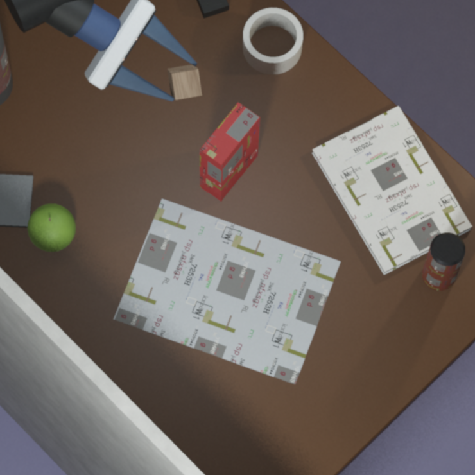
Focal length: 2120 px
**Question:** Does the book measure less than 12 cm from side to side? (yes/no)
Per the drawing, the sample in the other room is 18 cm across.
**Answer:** No

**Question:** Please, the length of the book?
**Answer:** 23 cm

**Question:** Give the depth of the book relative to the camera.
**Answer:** 332 cm

